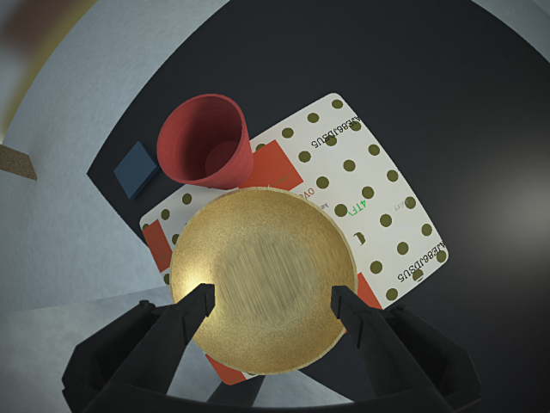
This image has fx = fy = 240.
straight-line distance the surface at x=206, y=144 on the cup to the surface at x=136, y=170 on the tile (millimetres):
120
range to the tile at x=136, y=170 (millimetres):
303
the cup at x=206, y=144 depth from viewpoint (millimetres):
276
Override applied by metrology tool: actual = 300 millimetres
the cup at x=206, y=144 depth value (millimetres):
300
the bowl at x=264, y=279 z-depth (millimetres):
277
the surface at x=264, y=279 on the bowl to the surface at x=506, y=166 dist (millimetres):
392
